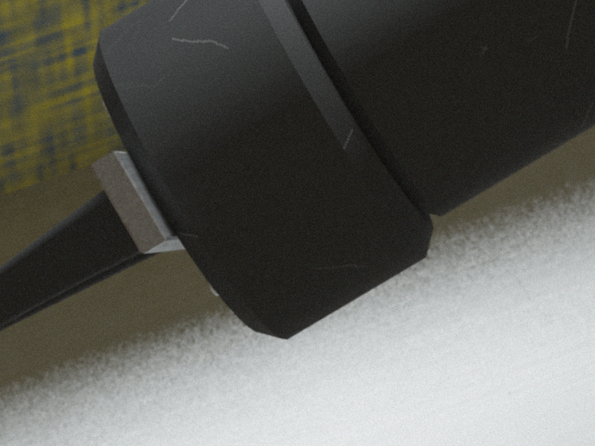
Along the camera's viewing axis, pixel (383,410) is 98.3 cm out.
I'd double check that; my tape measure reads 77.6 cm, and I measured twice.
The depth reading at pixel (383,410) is 77.6 cm.
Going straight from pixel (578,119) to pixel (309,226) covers 4.7 cm.
